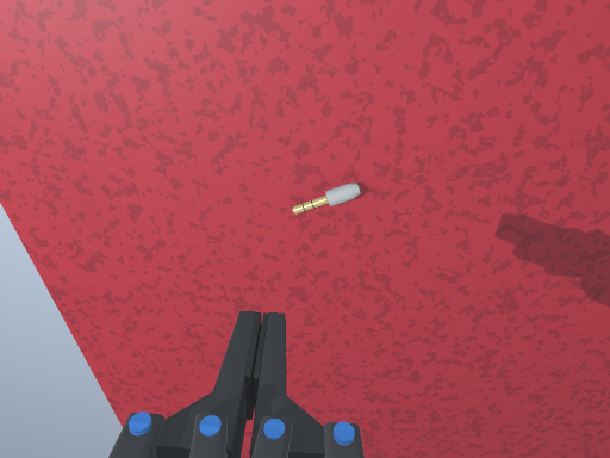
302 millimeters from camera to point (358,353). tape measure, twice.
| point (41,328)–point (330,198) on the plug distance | 1136 millimeters |
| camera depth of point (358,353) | 302 millimeters |
